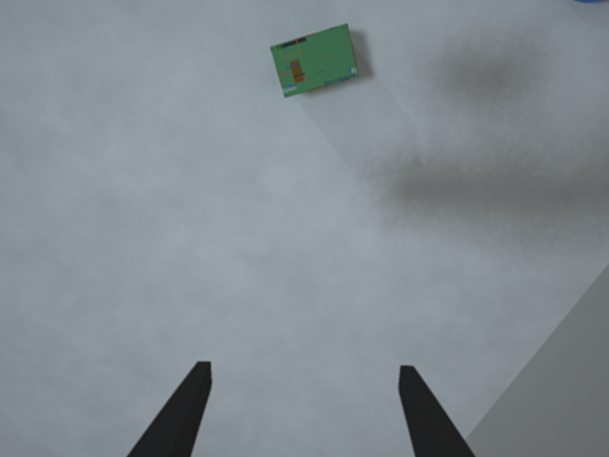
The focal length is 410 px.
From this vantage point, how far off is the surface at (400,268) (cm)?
45.6
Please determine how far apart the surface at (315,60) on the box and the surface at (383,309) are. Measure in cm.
29.1
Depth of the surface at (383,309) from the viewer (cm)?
47.7
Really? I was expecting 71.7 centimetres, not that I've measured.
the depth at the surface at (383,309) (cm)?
47.7
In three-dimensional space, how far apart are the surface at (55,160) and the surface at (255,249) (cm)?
22.2
